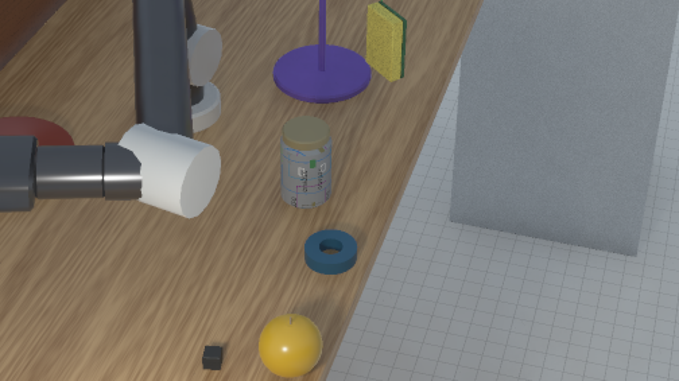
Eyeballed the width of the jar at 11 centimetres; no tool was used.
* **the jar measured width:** 7 centimetres
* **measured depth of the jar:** 187 centimetres
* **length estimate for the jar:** 13 centimetres
